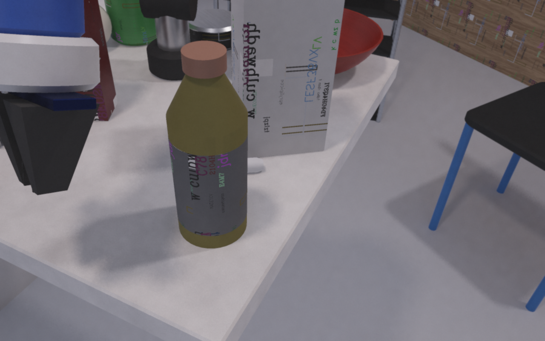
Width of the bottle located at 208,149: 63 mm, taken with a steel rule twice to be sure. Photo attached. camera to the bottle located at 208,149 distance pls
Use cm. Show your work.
True span = 6.3 cm (as stated)
Edges: (169, 144), (247, 144)
Span in the image = 247 - 169 = 78 px
Focal length ~ 470 px
Depth = focal length * true span / span in the image = 470 * 6.3 / 78 = 38.0 cm
